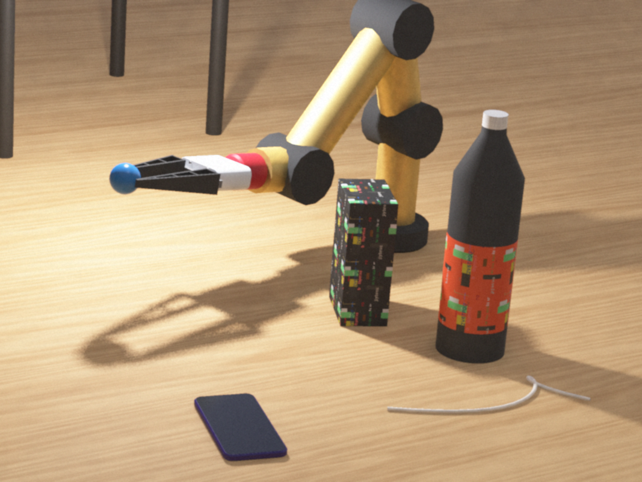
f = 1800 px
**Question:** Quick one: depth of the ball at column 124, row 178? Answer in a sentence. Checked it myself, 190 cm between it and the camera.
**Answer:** It's 190 cm away.

